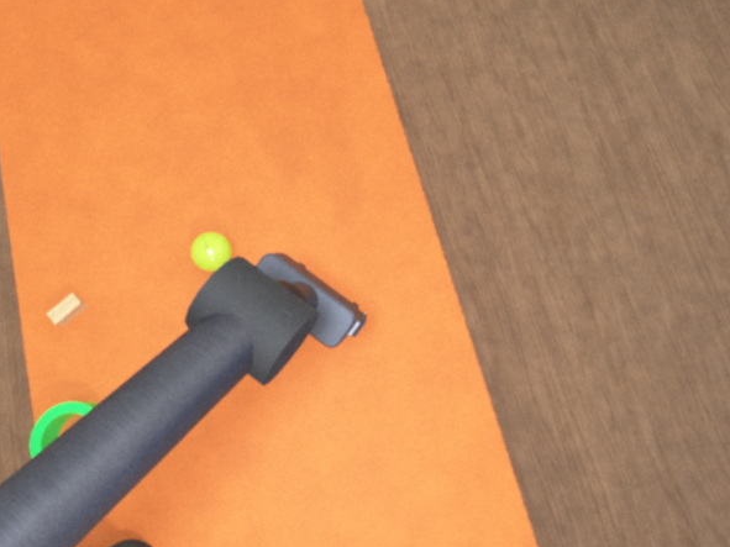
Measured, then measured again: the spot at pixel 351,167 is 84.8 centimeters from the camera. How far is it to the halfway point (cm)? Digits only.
42.4
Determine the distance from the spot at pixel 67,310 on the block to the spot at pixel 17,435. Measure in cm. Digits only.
86.5
